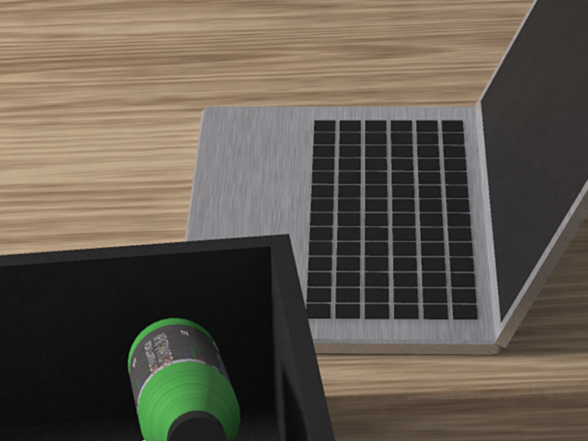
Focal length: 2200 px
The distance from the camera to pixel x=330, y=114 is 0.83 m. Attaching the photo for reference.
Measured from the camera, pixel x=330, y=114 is 0.83 m away.
